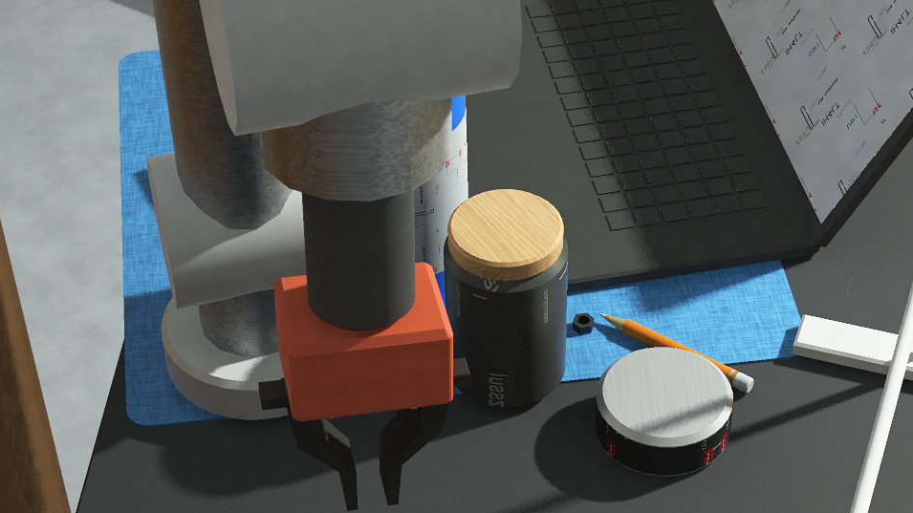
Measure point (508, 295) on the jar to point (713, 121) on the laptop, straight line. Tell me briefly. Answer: It's about 0.3 meters.
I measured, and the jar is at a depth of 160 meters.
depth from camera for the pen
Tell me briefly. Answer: The camera is 1.4 meters from the pen.
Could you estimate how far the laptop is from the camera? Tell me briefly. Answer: 1.5 meters from the camera.
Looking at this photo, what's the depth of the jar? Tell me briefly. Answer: It looks closer to 1.2 meters, so I'd double-check that 160 meters.
